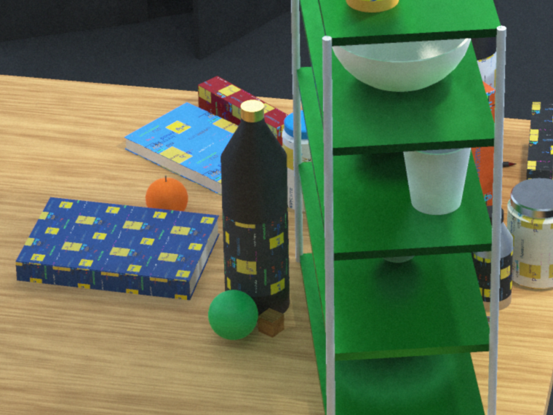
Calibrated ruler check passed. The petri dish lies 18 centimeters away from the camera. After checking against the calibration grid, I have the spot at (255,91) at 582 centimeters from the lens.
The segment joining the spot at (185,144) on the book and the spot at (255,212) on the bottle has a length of 47 centimeters.
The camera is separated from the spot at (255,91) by 582 centimeters.
